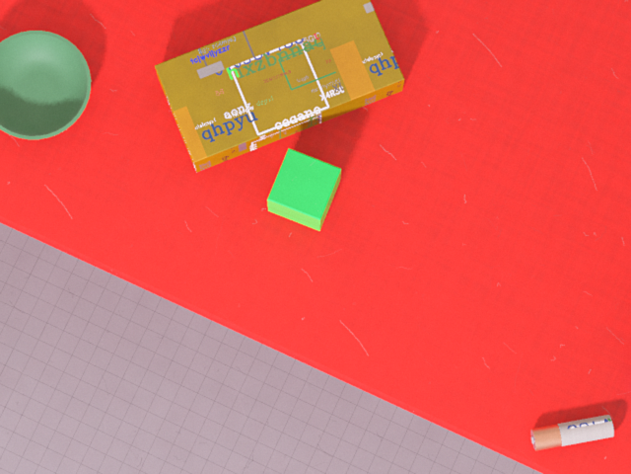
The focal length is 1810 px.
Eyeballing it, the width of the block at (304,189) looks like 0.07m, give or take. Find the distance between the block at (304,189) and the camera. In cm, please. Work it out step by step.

True size ≈ 4.9 cm
Opposite edges: (276, 178), (331, 200)
Apparent size = √((331 − 276)² + (200 − 178)²) = 59 px
Distance = focal length × true size ÷ apparent size = 1810 × 4.9 ÷ 59 = 150.3 cm
